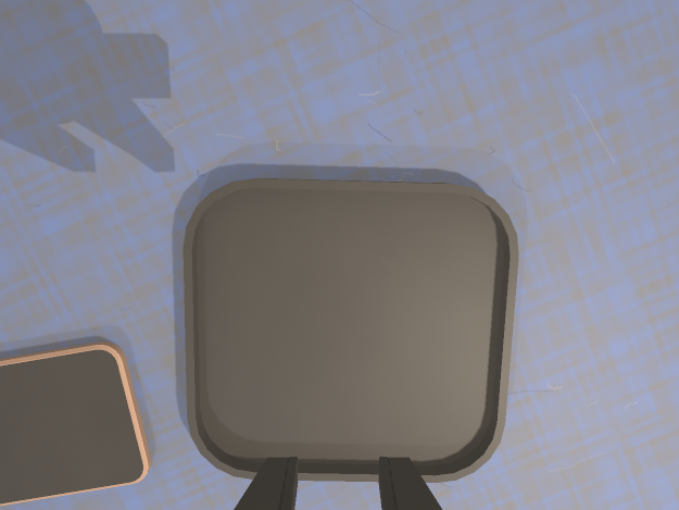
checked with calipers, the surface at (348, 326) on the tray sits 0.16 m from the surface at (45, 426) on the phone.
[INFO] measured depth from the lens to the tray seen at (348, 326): 0.29 m
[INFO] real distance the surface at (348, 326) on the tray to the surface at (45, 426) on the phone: 0.16 m
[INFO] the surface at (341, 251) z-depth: 0.28 m
